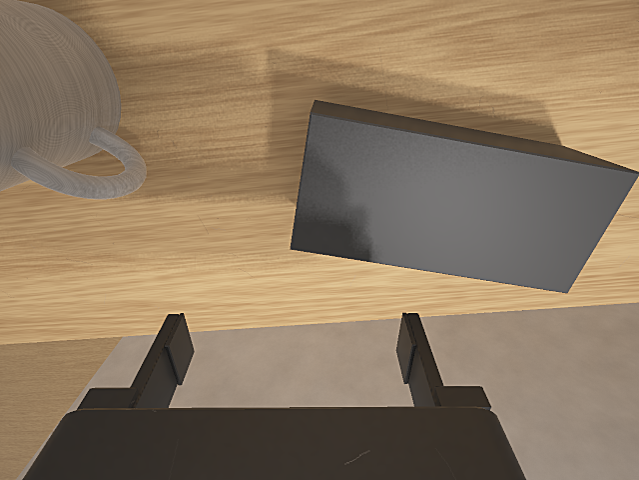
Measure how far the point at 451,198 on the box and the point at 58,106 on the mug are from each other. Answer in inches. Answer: approx. 7 inches
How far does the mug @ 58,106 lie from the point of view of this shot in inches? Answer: approx. 5.9 inches
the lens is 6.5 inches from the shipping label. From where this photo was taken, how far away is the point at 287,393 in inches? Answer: approx. 24.4 inches
